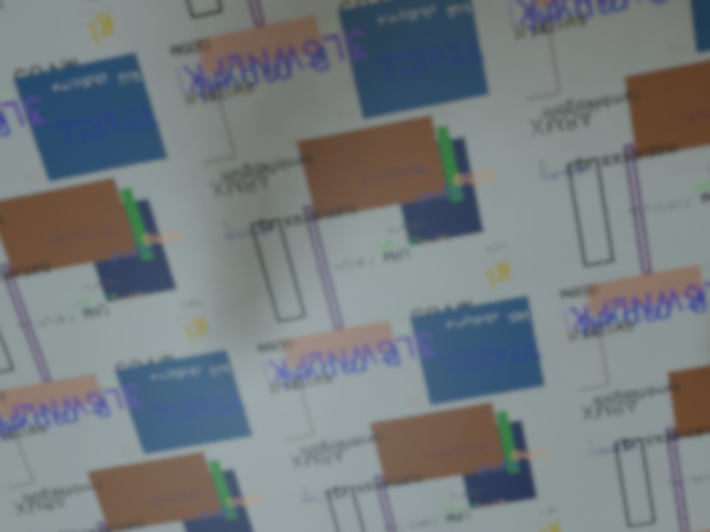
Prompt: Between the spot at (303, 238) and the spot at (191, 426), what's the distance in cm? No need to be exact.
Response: roughly 4 centimeters

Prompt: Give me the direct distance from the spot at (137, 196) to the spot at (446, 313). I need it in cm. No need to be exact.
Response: roughly 5 centimeters

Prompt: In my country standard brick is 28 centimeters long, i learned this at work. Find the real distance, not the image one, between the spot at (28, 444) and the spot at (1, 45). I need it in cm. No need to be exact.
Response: roughly 7 centimeters

